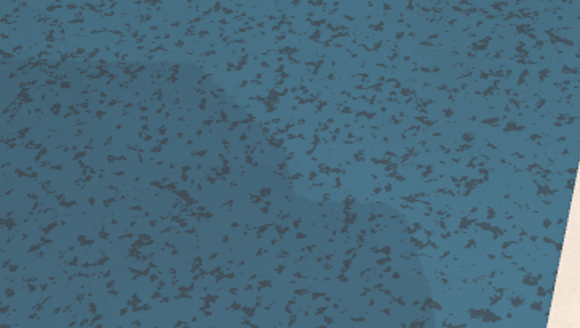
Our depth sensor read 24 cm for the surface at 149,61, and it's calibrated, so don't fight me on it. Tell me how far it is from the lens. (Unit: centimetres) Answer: 24 cm
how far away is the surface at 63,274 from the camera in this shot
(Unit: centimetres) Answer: 19.9 cm
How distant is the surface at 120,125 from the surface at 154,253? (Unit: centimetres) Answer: 3.6 cm
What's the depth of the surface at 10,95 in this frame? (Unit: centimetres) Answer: 23.7 cm
